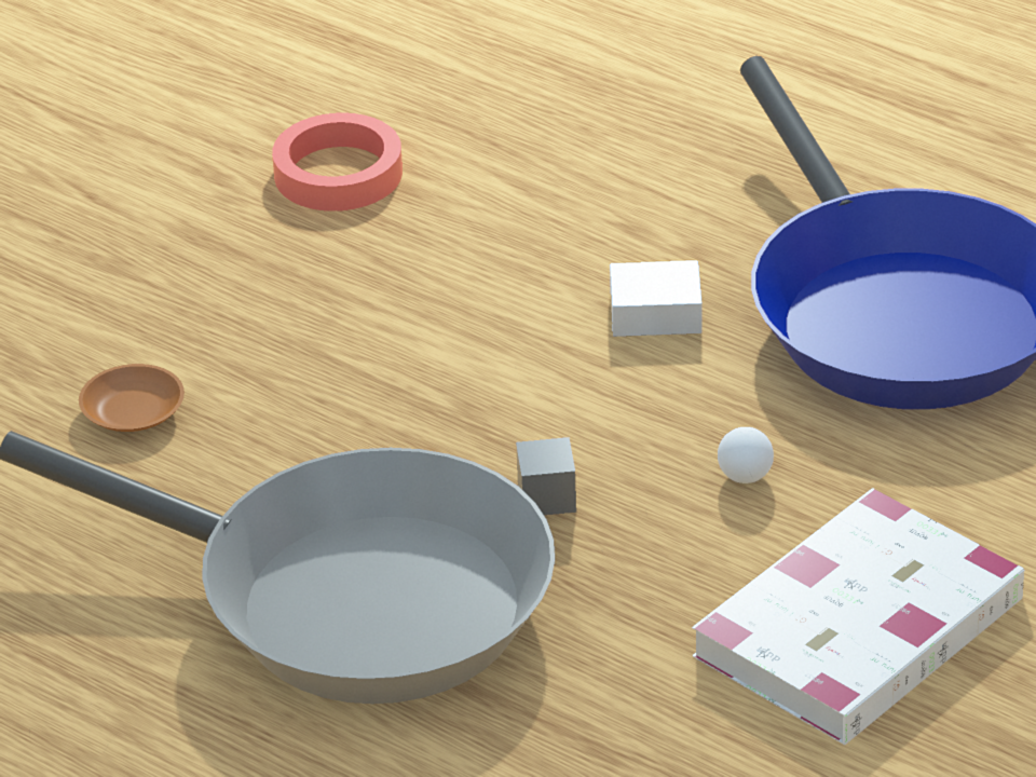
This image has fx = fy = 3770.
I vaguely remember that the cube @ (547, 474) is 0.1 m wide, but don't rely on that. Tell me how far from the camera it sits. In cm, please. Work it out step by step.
True size ≈ 3.9 cm
Edges: (518, 479), (574, 474)
Size in the image = √((574 − 518)² + (479 − 474)²) = 56 px
Distance from the camera = focal length × true size / size in the image = 3770 × 3.9 / 56 = 262.6 cm
